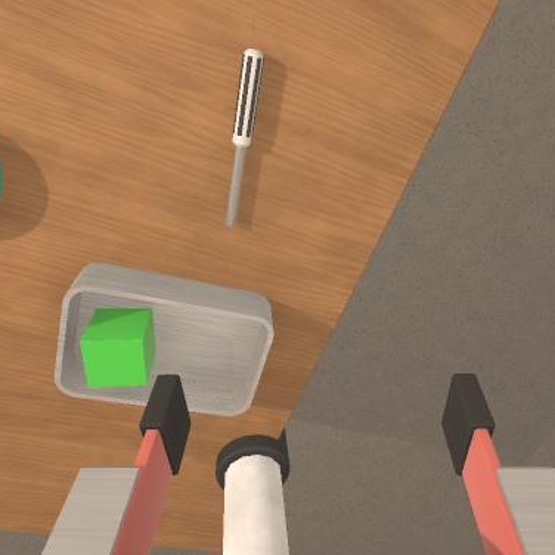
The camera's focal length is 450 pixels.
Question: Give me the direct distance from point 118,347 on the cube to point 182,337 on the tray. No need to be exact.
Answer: about 8 centimeters

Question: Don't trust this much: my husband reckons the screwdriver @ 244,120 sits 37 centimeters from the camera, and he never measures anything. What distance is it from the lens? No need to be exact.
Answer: about 36 centimeters

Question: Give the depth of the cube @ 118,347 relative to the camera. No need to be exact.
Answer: about 41 centimeters

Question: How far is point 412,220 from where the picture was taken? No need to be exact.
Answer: about 143 centimeters

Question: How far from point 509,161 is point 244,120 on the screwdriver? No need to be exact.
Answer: about 128 centimeters

